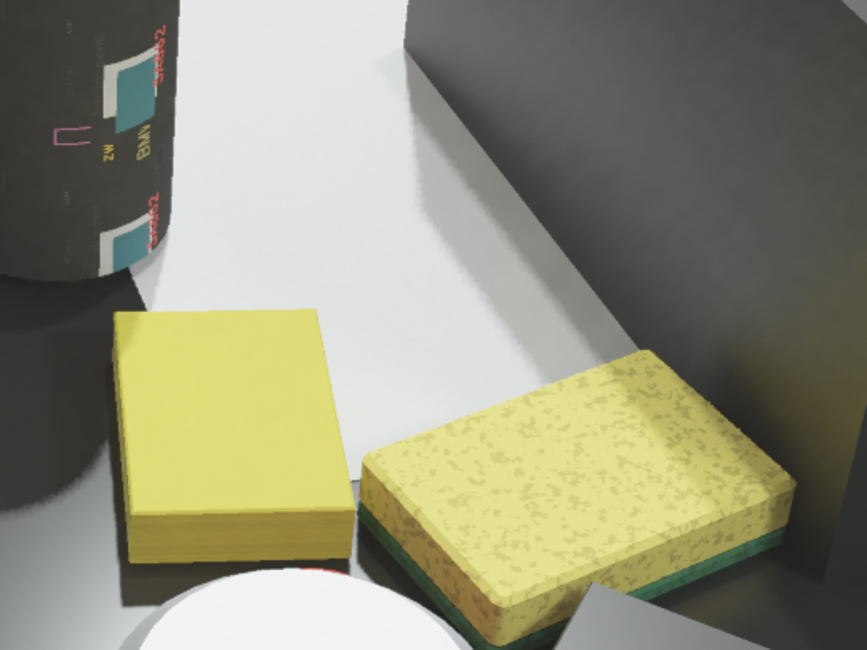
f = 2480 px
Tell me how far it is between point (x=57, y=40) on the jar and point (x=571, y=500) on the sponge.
0.206 meters

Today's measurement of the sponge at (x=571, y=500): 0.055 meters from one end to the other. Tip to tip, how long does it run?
0.055 meters

